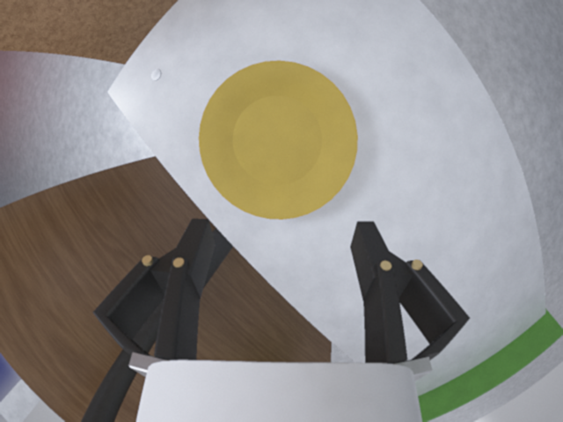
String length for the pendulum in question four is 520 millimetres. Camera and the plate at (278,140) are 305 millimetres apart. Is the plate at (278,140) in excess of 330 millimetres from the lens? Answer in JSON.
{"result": false}
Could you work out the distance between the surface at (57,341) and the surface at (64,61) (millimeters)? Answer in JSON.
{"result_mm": 1655}
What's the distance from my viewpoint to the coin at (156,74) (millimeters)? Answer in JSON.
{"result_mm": 297}
